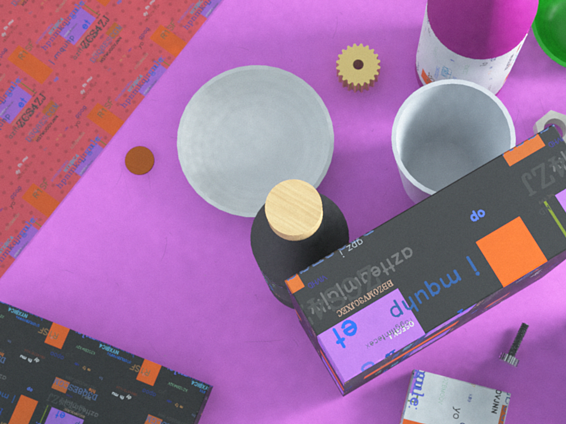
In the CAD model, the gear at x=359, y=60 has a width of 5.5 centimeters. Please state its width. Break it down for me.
True size ≈ 5.5 cm (your figure)
There's nothing to calculate: the width is 5.5 cm.
